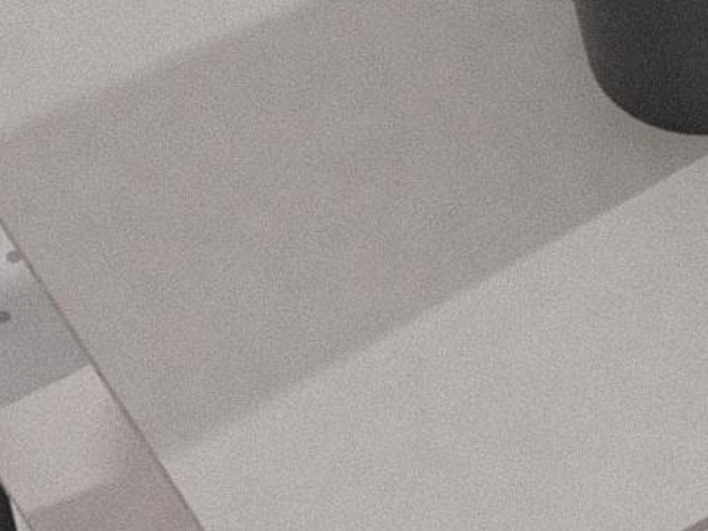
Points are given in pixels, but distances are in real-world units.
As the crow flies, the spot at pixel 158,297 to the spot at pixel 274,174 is 4.6 cm.
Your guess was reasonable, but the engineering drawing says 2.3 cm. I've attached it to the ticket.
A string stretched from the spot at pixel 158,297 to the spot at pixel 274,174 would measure 2.3 cm.
